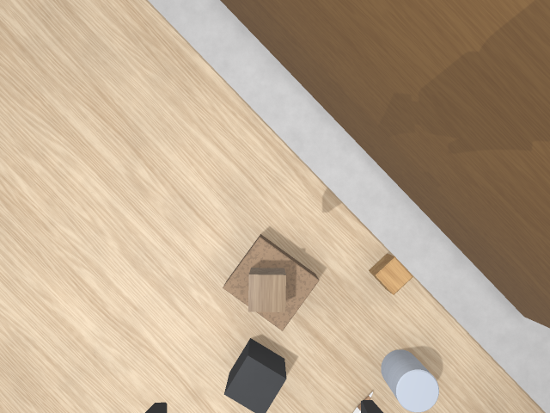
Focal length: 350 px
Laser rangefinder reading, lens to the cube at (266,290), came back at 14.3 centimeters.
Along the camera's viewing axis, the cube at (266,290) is 14.3 centimeters out.
